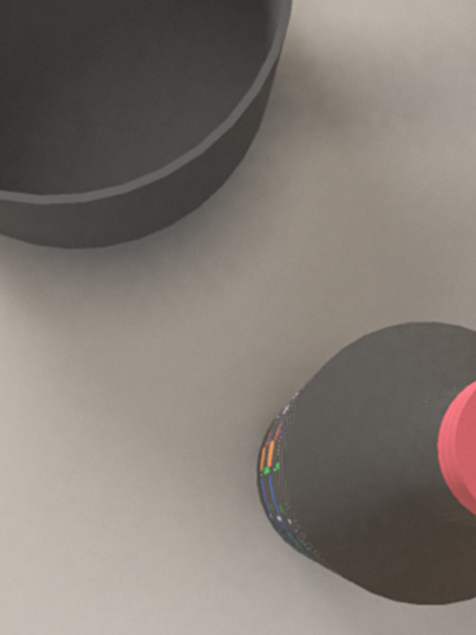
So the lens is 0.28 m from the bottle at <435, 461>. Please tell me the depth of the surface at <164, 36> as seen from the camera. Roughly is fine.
The camera is 0.6 m from the surface at <164, 36>.
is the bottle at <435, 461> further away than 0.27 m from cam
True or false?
True.
